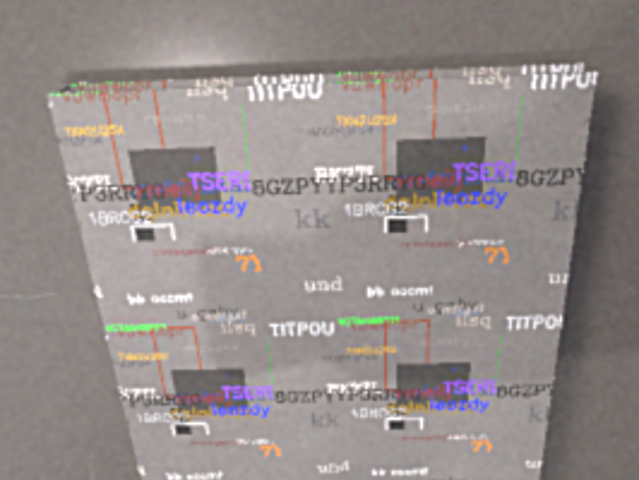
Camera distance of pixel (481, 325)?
0.175 metres
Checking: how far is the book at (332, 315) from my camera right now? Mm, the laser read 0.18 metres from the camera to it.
0.18 metres
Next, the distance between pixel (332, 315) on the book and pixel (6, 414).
0.112 metres
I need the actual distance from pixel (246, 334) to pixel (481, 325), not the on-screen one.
0.063 metres
